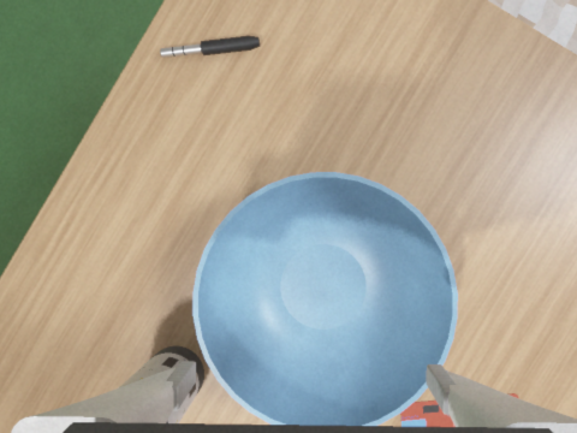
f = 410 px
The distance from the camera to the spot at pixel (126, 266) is 11.9 inches.
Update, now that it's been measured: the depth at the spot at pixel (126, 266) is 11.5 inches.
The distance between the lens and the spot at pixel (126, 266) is 11.5 inches.
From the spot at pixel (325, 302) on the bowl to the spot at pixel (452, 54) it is 7.5 inches.
